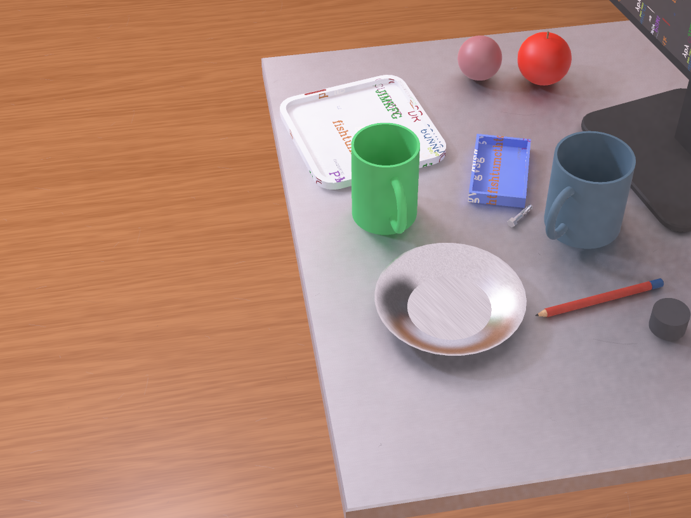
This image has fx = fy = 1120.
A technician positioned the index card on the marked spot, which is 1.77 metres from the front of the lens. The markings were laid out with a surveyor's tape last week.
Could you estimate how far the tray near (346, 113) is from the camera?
It's about 1.39 metres away.
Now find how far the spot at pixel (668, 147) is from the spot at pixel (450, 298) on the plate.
That's roughly 0.36 metres.
